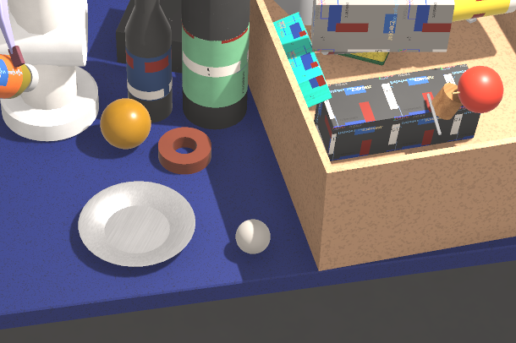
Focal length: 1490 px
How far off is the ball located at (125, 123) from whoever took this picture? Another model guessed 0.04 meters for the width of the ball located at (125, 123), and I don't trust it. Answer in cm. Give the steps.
Real size: about 6.6 cm
Edge pixels: (107, 106), (143, 141)
Apparent size = sqrt((143 - 107)^2 + (141 - 106)^2) = 50 px
Depth = focal length * real size / apparent size = 1490 * 6.6 / 50 = 196.7 cm
